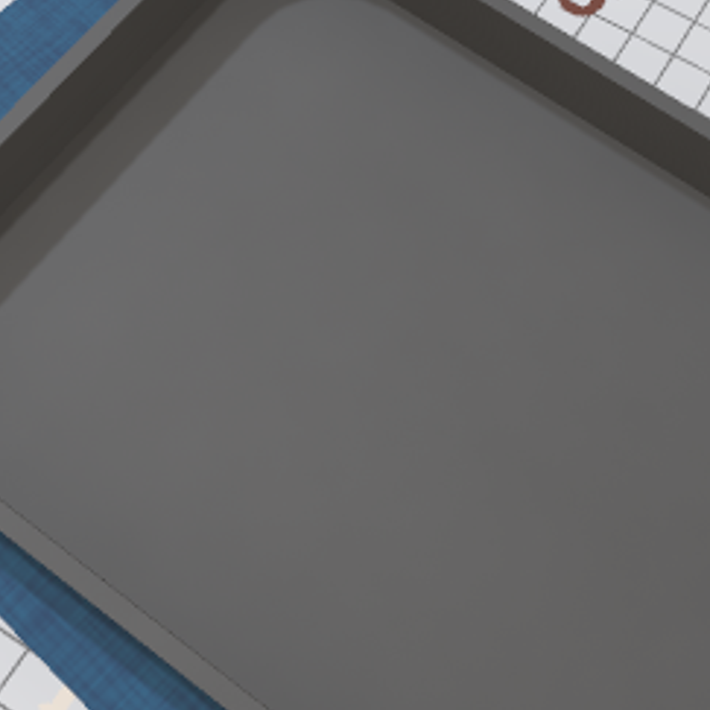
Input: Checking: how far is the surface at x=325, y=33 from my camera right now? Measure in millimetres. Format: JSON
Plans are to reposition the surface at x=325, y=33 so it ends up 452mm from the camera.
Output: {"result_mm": 343}
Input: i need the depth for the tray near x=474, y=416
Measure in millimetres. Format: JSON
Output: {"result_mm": 301}
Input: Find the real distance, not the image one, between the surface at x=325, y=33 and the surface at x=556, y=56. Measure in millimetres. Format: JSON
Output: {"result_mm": 73}
